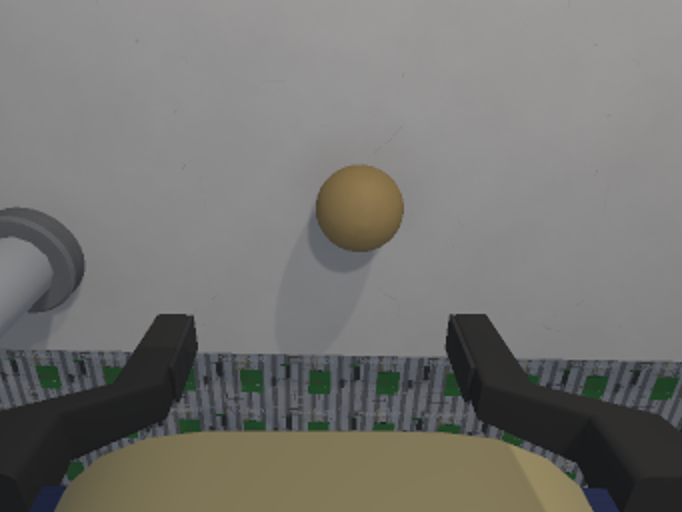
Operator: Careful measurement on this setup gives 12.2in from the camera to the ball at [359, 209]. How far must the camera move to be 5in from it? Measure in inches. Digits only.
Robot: 7.2
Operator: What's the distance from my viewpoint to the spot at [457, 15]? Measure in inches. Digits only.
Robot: 12.2
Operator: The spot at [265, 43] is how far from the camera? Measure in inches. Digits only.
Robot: 12.3
